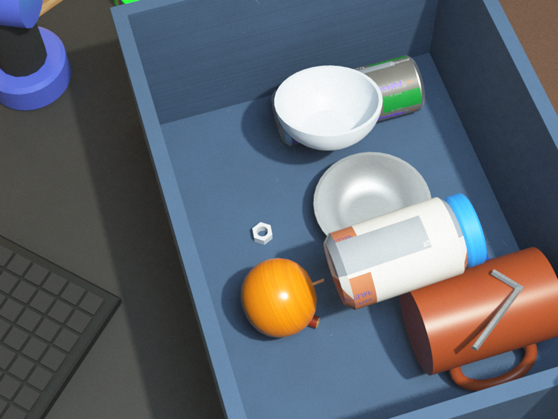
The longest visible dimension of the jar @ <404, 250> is 11.8 cm.
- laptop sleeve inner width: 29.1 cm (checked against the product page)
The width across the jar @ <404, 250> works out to 6.1 cm.
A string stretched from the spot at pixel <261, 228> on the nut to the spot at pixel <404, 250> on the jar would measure 19.2 cm.
